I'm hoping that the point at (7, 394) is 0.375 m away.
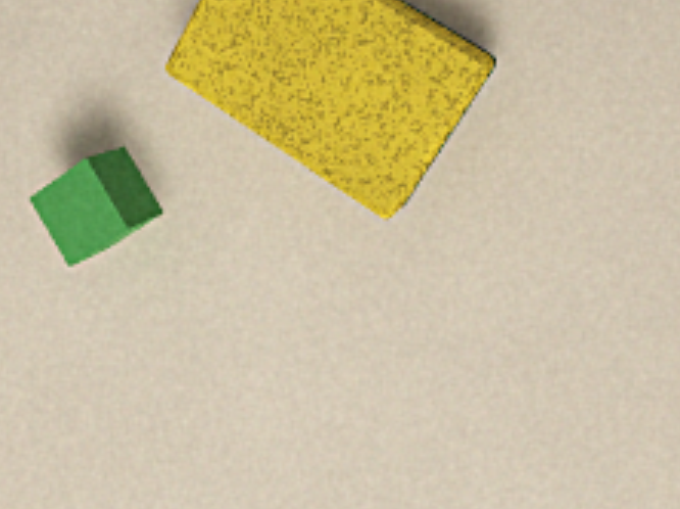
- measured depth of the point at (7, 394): 0.444 m
